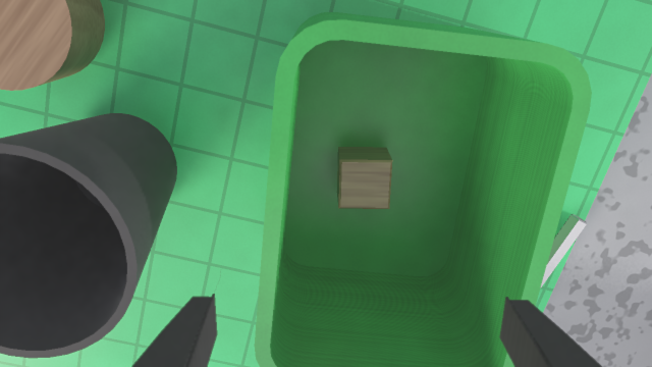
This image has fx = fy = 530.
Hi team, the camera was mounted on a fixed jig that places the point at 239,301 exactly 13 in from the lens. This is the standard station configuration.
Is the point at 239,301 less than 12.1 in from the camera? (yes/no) No
